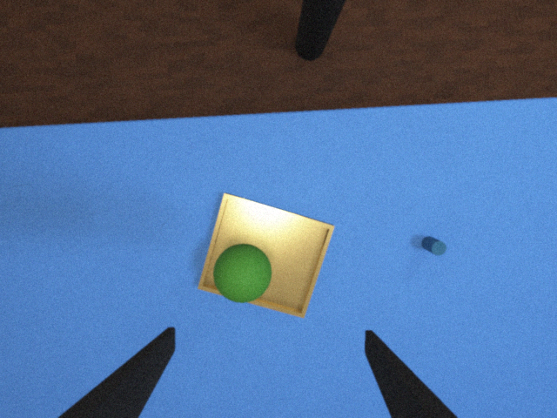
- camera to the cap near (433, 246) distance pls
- about 364mm
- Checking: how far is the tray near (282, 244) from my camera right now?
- about 384mm
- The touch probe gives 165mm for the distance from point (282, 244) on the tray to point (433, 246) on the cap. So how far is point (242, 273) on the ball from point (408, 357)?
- about 244mm
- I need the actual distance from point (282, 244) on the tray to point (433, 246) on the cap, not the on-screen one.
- 165mm
